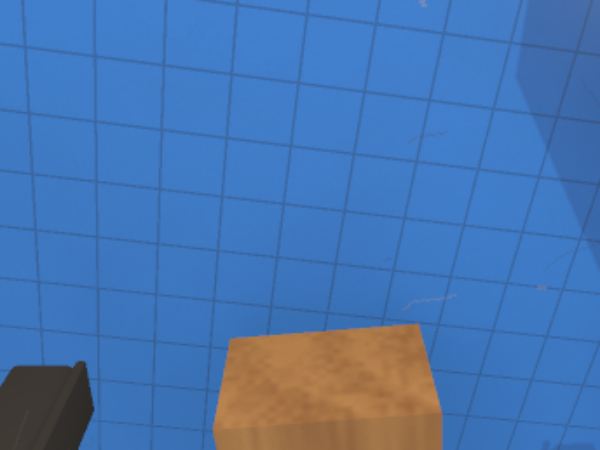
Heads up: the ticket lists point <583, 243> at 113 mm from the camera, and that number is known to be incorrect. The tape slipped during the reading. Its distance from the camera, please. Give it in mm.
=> 139
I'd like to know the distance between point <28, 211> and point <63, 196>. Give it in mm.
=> 9
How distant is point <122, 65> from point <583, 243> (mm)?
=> 104
